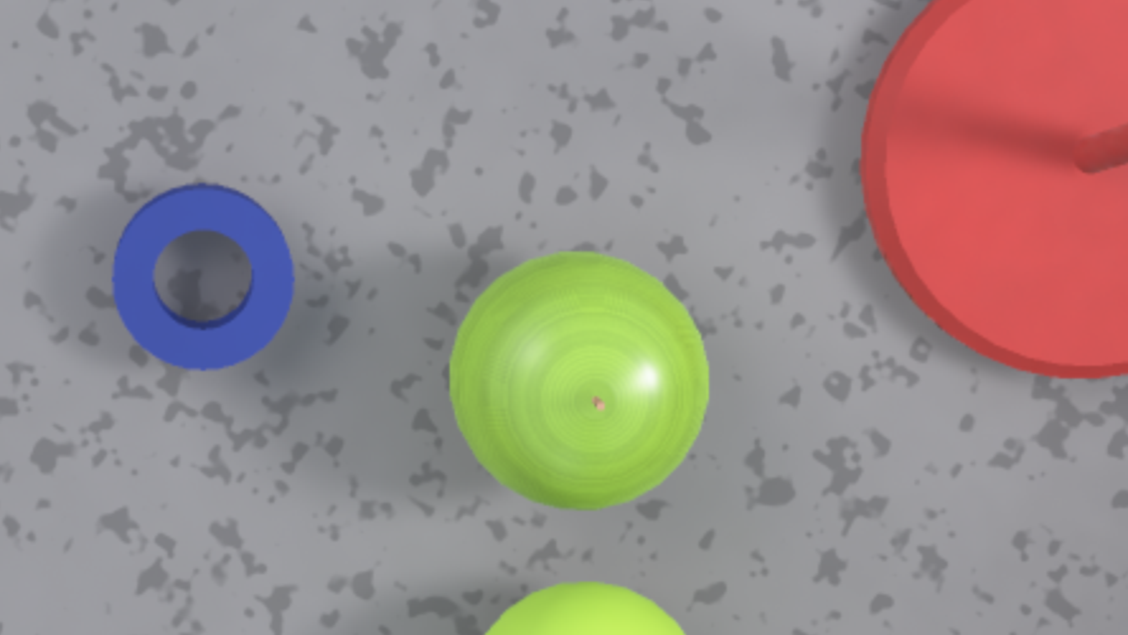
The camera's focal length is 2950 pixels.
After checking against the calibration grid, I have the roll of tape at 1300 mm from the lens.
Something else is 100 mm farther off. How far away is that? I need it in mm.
1400
